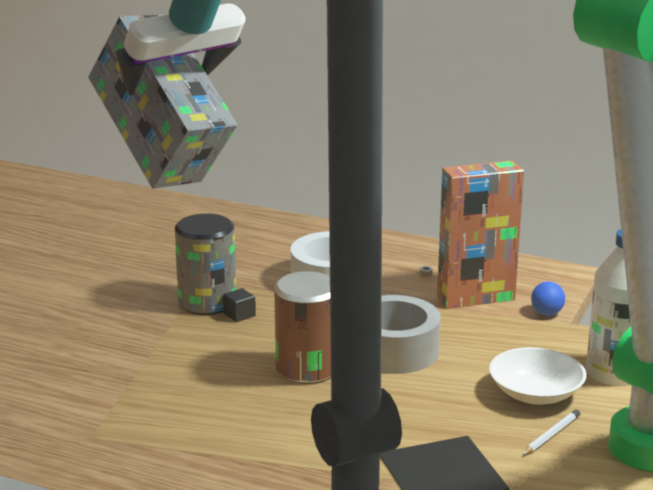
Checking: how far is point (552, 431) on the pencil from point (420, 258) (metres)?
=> 0.462
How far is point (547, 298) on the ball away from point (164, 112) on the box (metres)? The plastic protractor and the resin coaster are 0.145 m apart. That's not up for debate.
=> 0.541
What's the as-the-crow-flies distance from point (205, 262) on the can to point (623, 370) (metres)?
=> 0.545
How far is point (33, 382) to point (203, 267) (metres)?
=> 0.253
